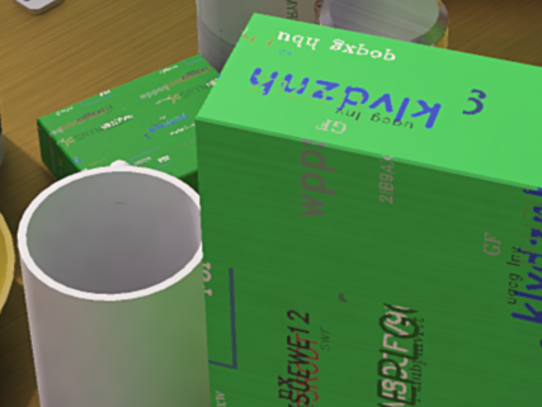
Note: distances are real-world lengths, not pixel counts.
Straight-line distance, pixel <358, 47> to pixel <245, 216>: 62 millimeters.
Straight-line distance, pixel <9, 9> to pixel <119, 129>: 150 millimeters.
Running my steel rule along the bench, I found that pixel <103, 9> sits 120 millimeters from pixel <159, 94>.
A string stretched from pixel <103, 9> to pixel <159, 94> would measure 120 millimeters.
